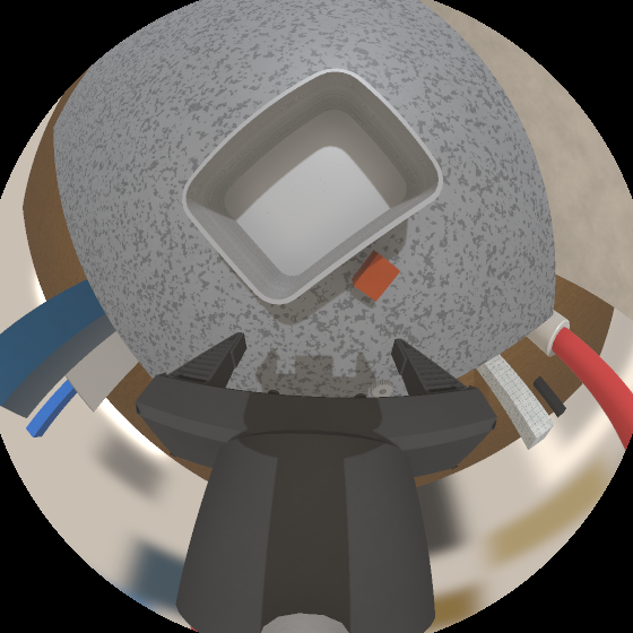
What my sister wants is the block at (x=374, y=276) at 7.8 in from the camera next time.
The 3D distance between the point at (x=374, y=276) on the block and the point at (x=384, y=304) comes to 2 in.
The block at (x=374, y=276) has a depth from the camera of 7.9 in.
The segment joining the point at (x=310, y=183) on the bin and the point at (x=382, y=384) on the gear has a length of 10.7 in.
